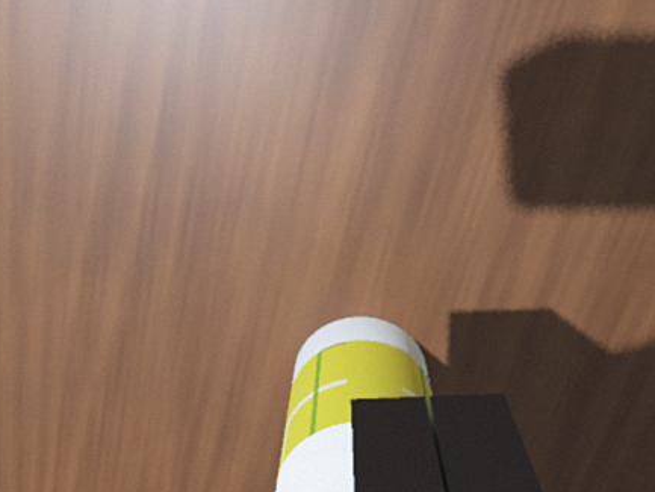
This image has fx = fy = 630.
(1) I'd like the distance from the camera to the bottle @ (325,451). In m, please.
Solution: 0.149
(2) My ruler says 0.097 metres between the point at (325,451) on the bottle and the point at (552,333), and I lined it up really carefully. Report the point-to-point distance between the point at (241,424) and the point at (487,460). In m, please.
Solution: 0.14
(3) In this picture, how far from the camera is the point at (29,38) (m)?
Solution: 0.179
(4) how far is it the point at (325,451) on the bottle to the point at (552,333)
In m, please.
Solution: 0.097
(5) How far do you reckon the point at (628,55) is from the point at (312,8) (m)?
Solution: 0.089
